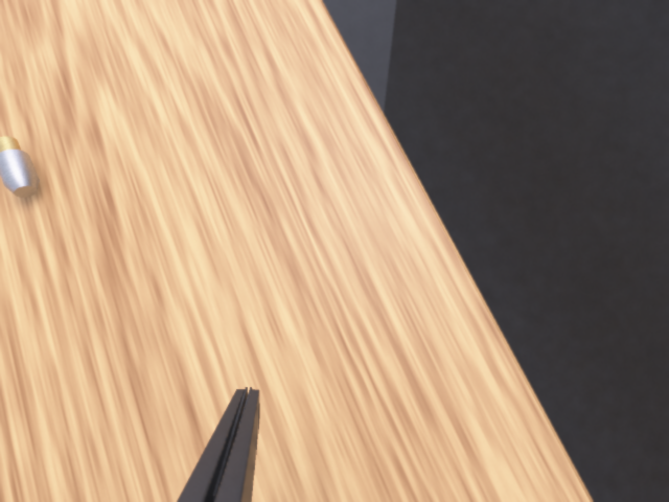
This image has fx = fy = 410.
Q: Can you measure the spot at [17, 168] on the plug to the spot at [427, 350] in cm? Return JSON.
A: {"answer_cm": 24.5}
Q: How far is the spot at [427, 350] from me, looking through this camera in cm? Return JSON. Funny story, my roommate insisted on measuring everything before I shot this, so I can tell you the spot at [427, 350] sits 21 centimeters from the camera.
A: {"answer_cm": 21}
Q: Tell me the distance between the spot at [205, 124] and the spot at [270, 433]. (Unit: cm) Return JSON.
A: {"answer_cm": 18.2}
